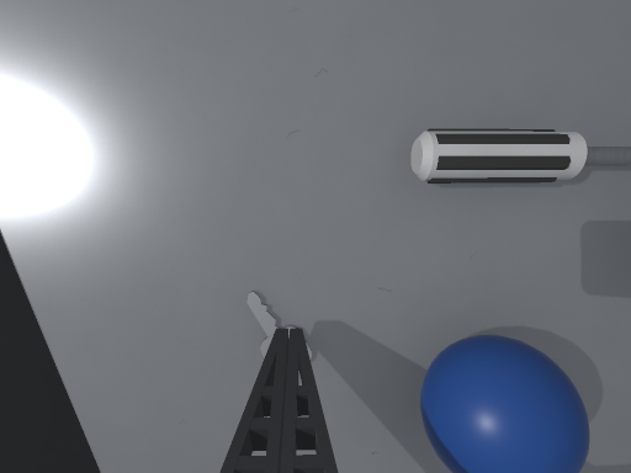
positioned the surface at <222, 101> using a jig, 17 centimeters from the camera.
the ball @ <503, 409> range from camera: 13.4 centimeters
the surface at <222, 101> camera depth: 17 centimeters
